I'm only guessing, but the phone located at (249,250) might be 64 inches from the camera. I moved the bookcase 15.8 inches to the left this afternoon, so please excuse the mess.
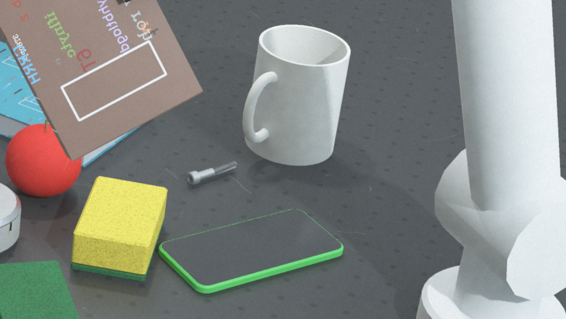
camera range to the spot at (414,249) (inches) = 56.8
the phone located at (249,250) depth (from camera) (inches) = 54.6
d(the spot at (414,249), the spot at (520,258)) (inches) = 8.9
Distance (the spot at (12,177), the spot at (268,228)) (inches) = 9.1
